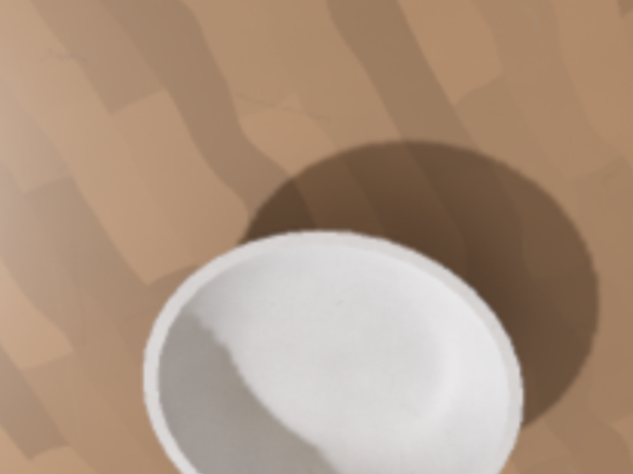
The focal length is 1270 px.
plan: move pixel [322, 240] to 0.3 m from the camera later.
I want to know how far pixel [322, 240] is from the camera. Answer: About 0.26 m
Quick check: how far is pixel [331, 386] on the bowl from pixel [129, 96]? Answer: About 0.08 m
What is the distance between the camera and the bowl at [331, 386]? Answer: About 0.3 m
